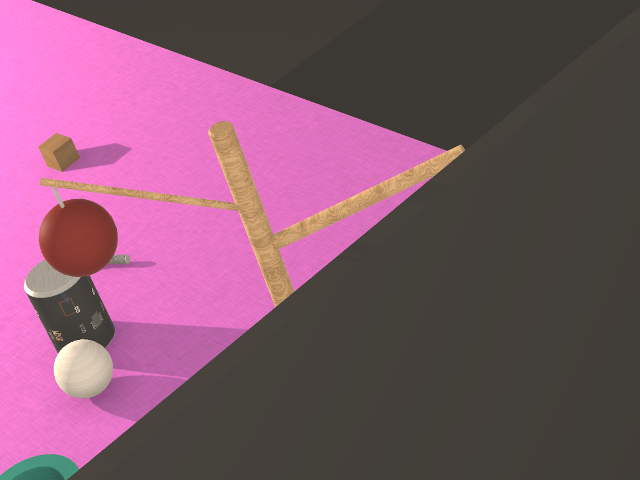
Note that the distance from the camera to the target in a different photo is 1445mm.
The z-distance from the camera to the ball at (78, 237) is 1146mm.
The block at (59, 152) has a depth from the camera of 1971mm.
